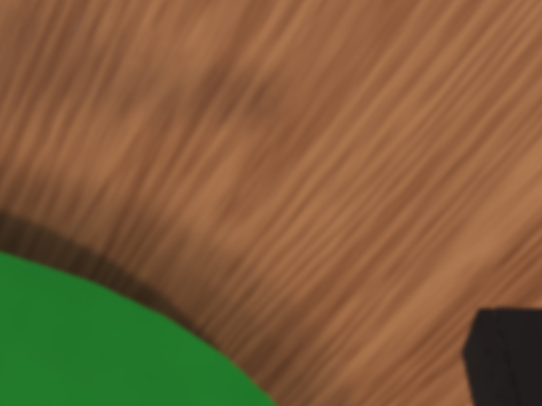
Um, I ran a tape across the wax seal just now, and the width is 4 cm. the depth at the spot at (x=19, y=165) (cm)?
18.8
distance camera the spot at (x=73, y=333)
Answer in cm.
20.5
